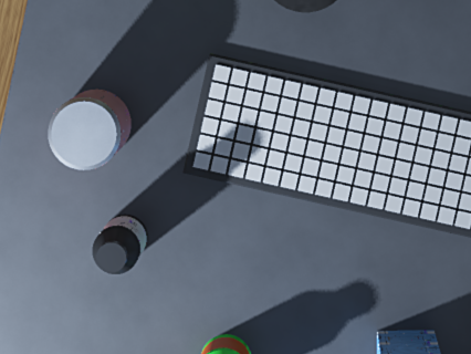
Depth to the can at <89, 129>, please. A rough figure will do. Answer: About 1.9 m.
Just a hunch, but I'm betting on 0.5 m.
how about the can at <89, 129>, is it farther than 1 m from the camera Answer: Yep.
